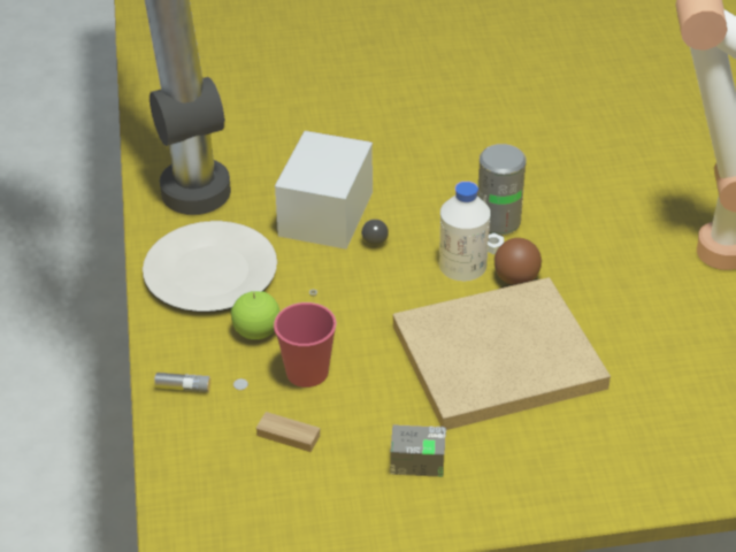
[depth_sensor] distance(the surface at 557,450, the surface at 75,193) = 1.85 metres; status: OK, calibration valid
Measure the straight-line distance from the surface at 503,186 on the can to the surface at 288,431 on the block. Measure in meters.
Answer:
0.49 metres
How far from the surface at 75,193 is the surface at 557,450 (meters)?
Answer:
1.85 metres
